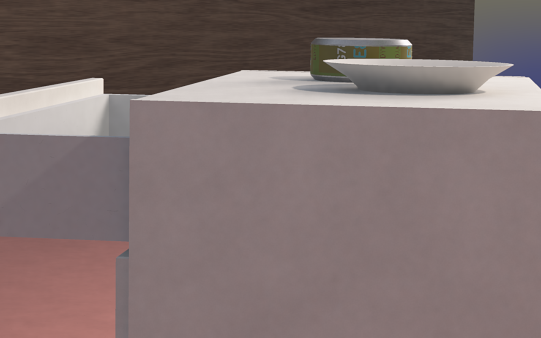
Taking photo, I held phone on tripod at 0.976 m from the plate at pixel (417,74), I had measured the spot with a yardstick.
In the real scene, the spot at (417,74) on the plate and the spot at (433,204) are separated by 0.151 m, point to point.
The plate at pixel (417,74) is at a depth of 0.976 m.
